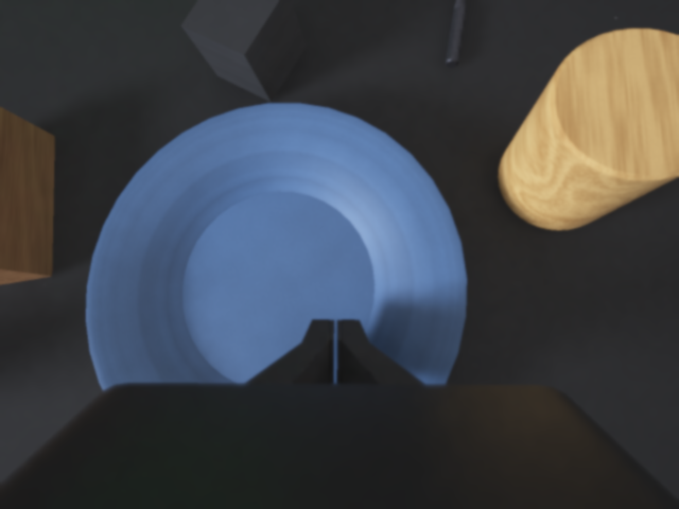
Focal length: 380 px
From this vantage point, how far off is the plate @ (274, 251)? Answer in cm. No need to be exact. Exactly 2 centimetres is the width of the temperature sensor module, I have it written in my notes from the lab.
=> 15 centimetres
